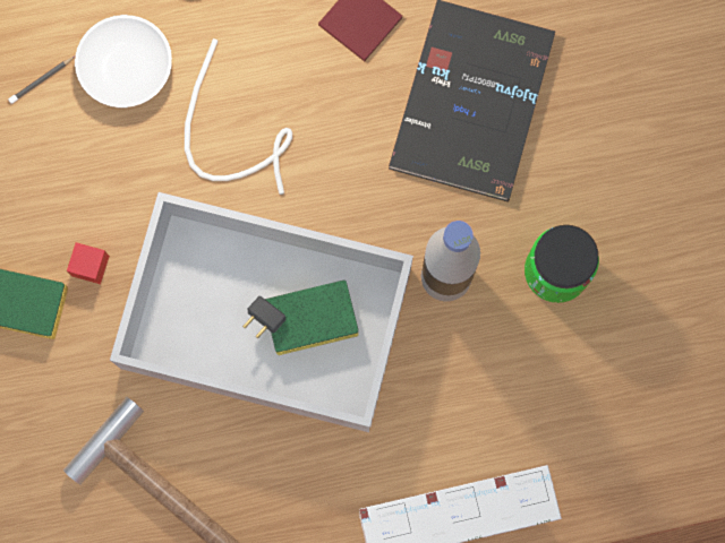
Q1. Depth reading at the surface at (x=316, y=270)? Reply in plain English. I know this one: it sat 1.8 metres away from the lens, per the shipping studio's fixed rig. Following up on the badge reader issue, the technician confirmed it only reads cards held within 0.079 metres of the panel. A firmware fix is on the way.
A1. You said it's 1.8 metres.

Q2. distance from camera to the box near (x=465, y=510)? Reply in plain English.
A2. Depth: 1.48 metres.

